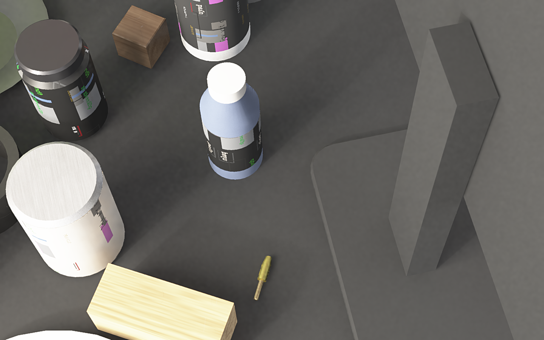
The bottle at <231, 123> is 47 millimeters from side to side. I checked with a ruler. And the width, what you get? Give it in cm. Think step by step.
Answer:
Actual size = 4.7 cm (from the question)
So the width is 4.7 cm.
